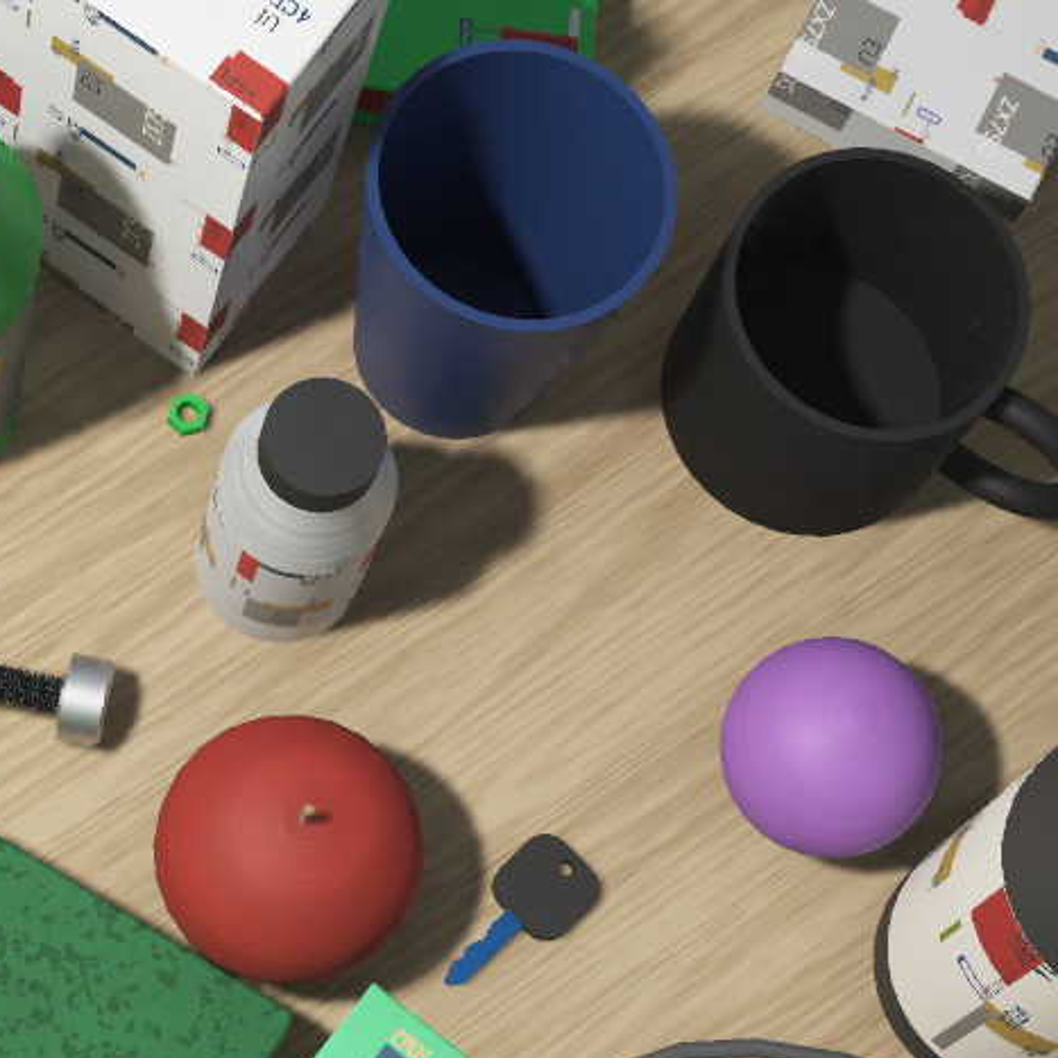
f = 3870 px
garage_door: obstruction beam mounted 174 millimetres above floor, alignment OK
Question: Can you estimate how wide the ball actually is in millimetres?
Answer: 55 millimetres

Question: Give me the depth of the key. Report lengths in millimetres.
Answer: 996 millimetres

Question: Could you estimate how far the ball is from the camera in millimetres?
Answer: 965 millimetres

